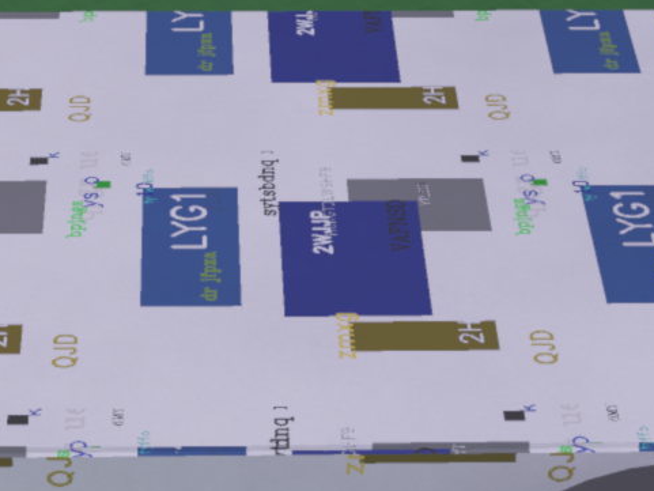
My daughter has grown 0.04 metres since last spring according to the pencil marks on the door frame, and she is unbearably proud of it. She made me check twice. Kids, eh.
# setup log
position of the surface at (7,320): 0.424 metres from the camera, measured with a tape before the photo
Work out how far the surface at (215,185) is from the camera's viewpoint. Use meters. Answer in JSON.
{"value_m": 0.459}
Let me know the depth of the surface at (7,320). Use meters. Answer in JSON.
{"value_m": 0.424}
